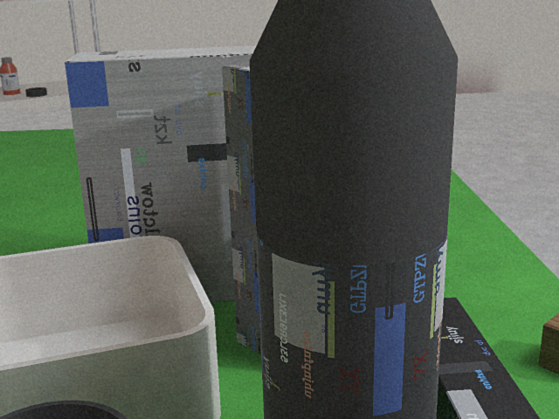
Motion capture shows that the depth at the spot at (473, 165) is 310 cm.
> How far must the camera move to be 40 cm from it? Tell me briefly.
Going by the figure you gave, it's 270 cm.
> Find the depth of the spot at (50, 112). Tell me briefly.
454 cm.
